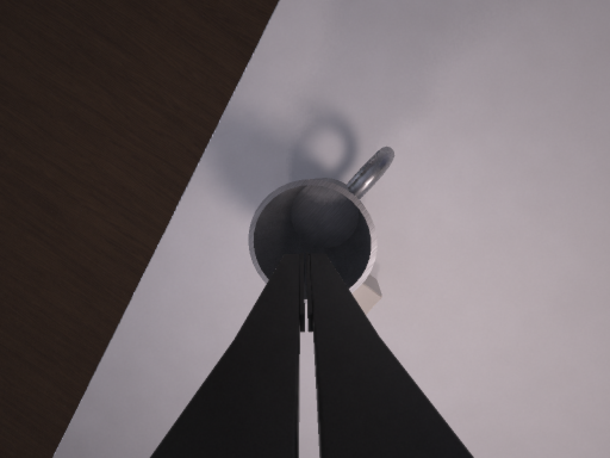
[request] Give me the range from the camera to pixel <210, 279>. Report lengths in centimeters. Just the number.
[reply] 27.6
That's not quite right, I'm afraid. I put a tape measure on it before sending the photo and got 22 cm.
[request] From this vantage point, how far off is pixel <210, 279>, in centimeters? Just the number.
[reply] 22
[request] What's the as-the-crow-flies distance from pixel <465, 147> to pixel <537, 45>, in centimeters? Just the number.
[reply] 6.8
